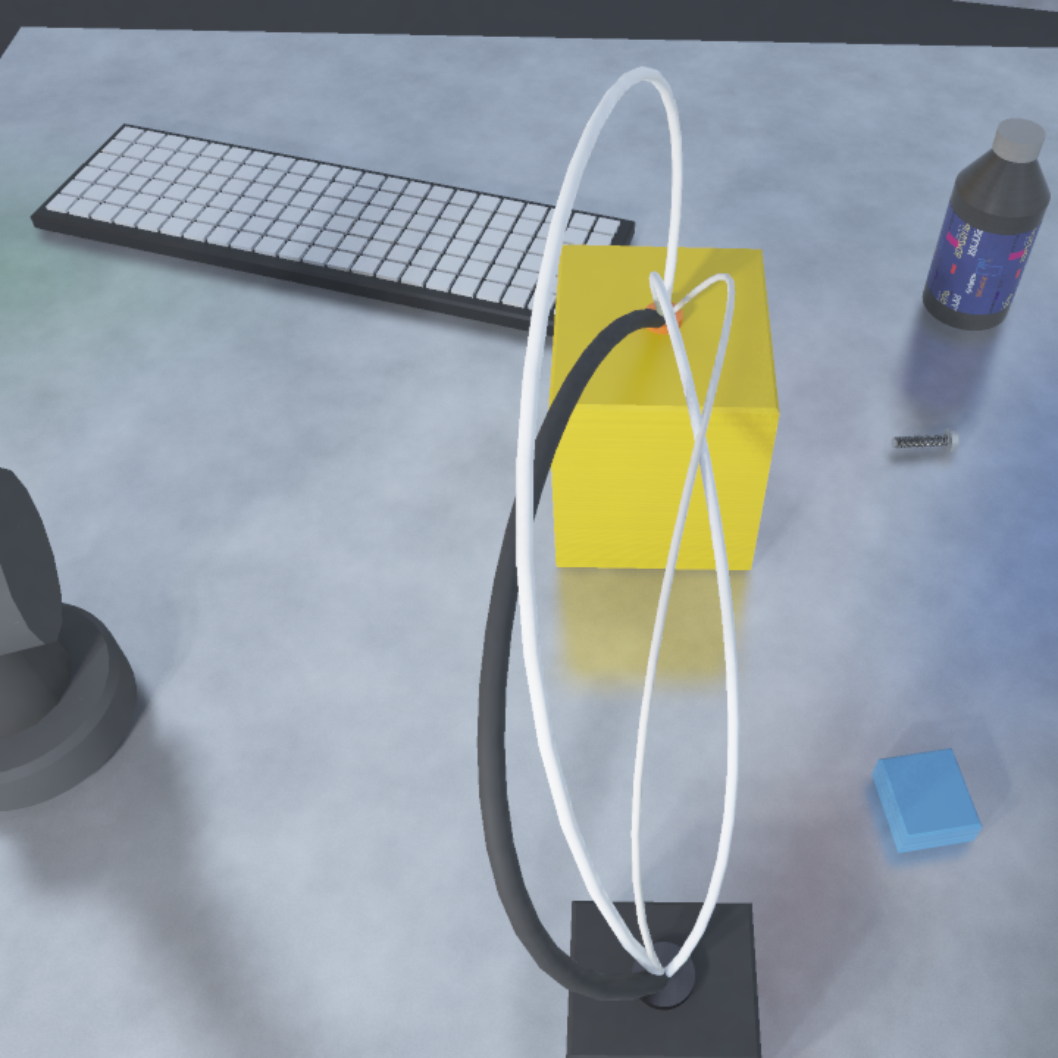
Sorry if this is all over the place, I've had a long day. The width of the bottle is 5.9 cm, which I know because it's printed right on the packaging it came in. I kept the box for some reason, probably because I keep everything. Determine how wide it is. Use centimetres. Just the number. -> 5.9
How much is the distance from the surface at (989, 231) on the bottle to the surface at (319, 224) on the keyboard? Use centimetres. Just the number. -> 46.6
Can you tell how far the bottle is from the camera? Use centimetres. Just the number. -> 71.7
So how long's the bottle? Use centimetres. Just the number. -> 14.2
